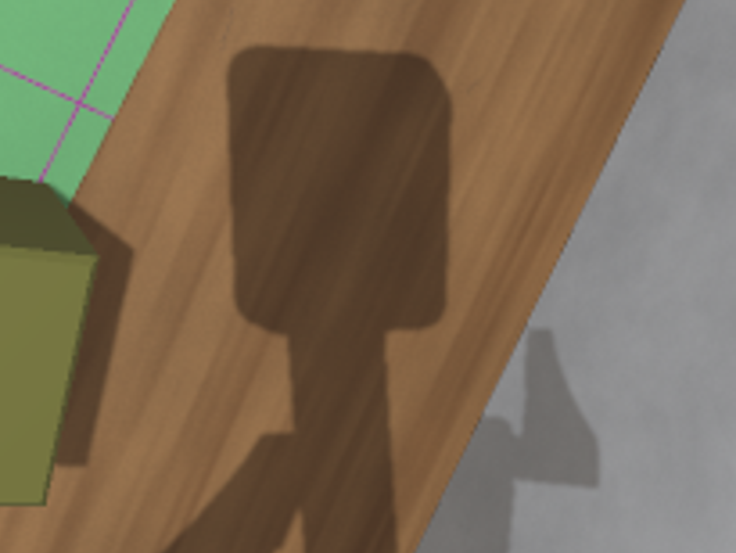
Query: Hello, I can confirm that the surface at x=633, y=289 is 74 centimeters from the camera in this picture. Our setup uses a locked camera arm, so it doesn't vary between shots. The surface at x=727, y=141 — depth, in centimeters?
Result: 70.8 cm.
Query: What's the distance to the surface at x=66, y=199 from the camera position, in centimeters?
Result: 23.2 cm.
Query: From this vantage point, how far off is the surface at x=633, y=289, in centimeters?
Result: 74 cm.
